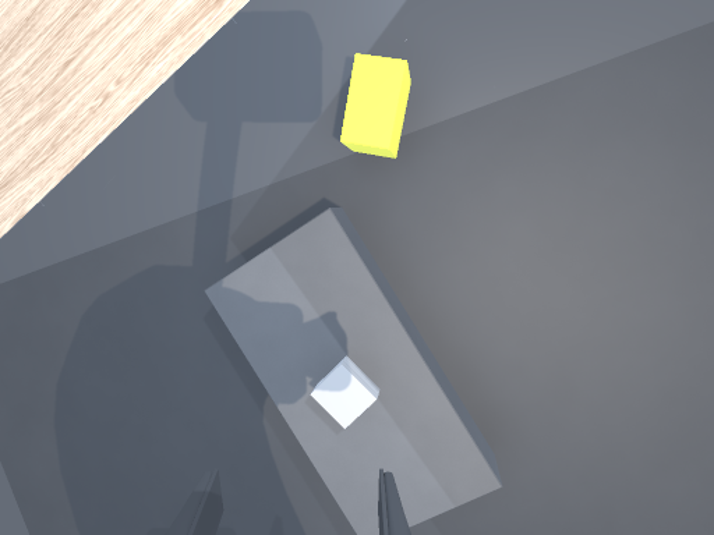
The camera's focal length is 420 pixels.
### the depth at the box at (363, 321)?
around 273 millimeters

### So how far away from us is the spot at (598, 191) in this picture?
around 274 millimeters

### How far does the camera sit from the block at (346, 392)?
around 265 millimeters

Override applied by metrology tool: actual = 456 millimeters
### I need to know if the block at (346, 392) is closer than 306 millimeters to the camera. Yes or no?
no

